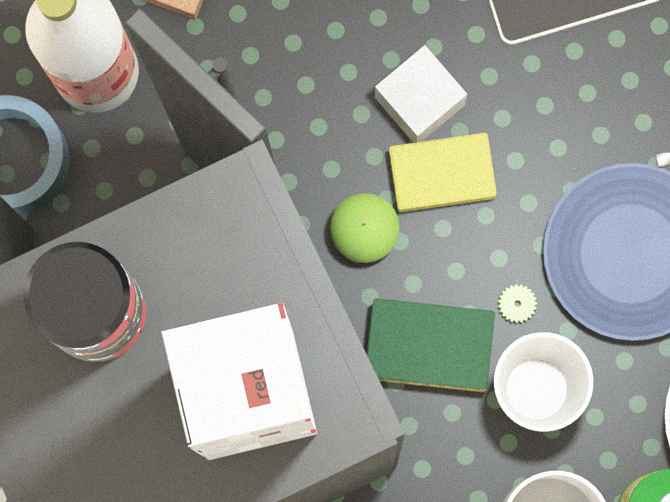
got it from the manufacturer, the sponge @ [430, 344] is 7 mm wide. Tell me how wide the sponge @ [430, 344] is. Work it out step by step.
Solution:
7 mm can't be right, so I'll go by the picture.
Depth ≈ 227.0 cm
Endpoints: (425, 385), (434, 304)
Size in the image = √((434 - 425)² + (385 - 304)²) = 81 px
Focal length ≈ 2620 px
Real size = depth × size in the image / focal length = 227.0 × 81 / 2620 = 7.0 cm
